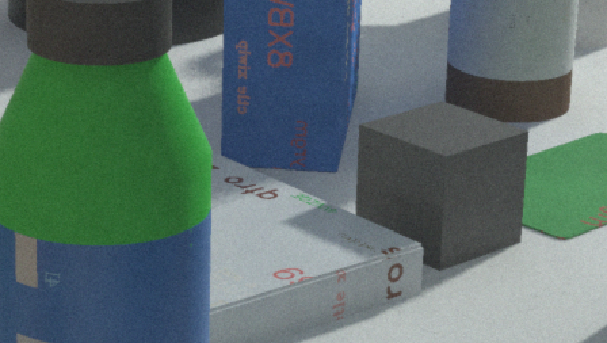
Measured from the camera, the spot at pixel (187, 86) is 30.5 in away.
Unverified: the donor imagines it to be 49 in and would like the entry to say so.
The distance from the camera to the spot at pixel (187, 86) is 30.5 in.
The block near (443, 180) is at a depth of 24.2 in.
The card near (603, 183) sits 27.3 in from the camera.
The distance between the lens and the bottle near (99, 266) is 17.6 in.
